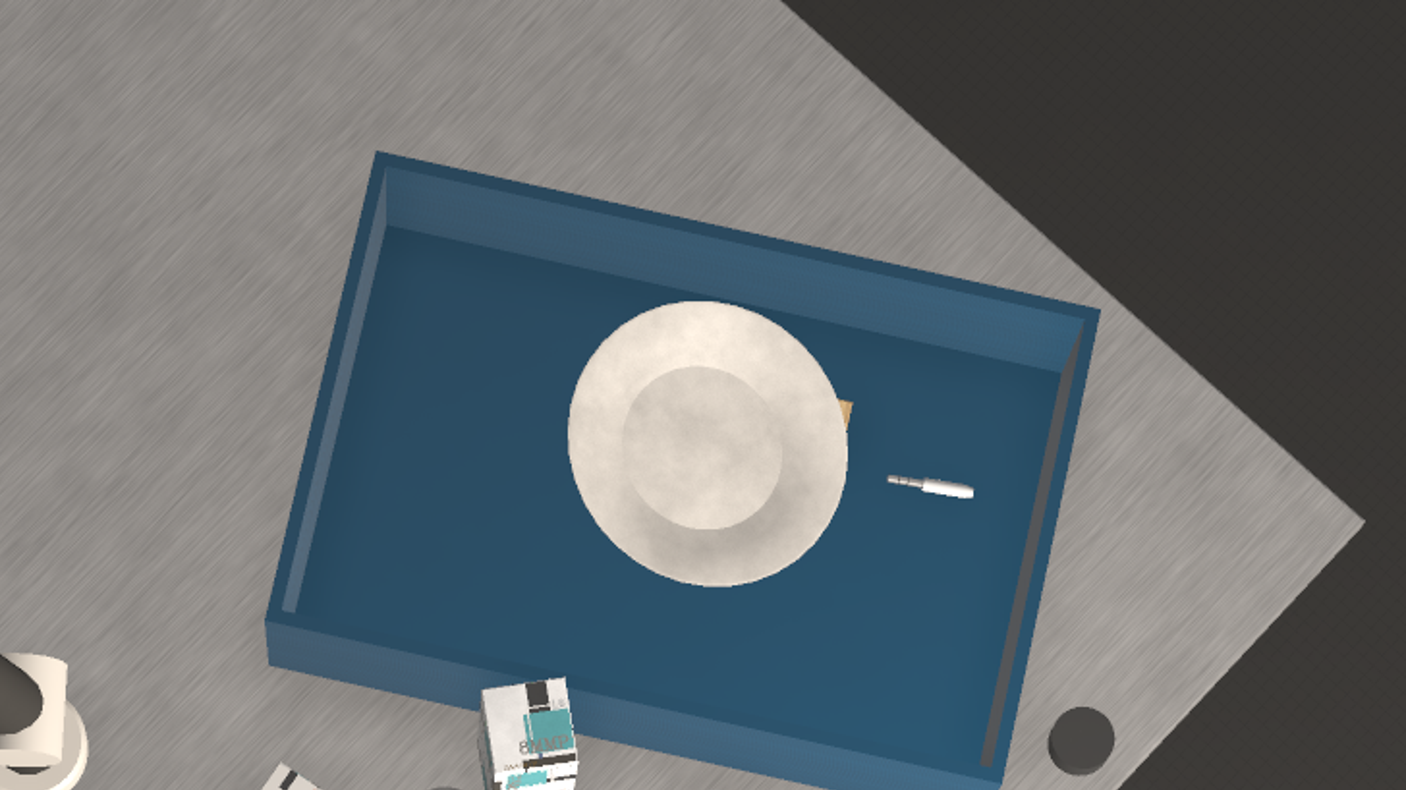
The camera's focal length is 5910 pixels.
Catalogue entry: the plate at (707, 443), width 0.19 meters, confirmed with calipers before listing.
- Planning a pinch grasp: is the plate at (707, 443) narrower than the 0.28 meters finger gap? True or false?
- true
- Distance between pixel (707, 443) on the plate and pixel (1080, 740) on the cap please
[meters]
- approx. 0.31 meters
